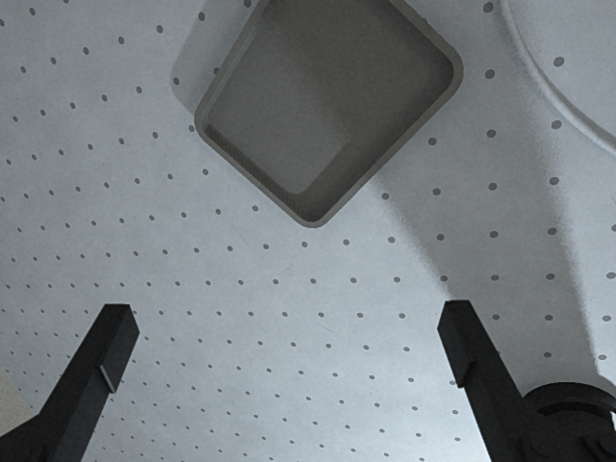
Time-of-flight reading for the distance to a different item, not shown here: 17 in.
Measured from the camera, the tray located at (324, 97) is 12.3 in away.
